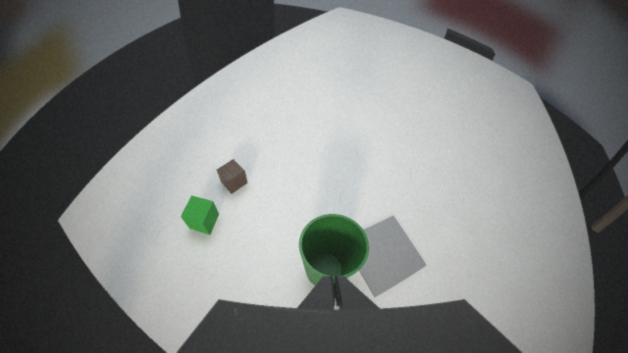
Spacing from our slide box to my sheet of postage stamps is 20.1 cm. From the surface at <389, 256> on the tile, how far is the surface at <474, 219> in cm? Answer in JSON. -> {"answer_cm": 19.2}
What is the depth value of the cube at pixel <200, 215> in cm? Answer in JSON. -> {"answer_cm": 31.6}
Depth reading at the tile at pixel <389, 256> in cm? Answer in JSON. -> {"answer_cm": 33.6}
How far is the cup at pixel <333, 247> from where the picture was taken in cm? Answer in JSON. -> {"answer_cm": 31.6}
